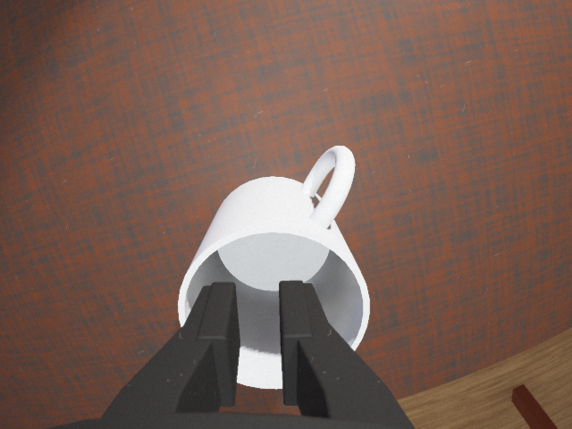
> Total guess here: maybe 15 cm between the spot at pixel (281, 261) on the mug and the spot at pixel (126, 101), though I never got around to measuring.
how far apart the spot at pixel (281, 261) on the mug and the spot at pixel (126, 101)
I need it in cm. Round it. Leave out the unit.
16
